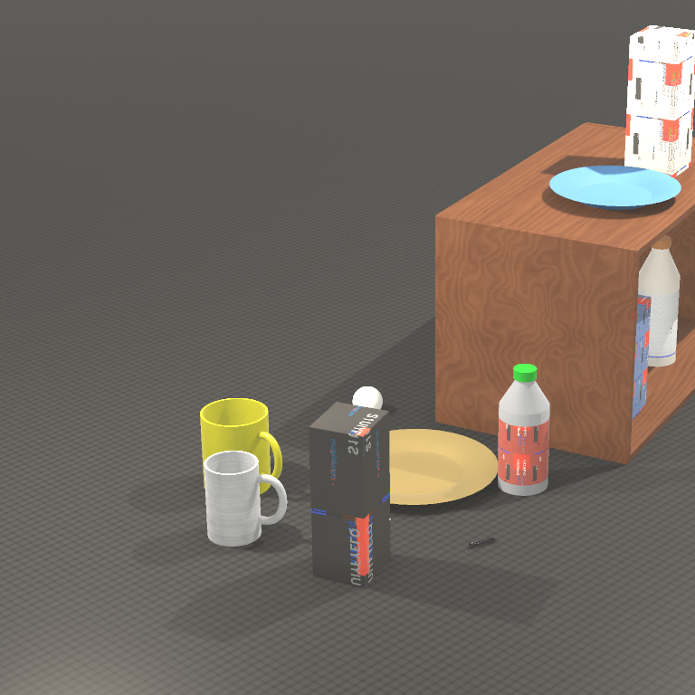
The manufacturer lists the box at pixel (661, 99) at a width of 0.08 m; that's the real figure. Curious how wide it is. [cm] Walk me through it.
Actual size ≈ 8.0 cm (from the question)
There's nothing to calculate: the width is 8.0 cm.
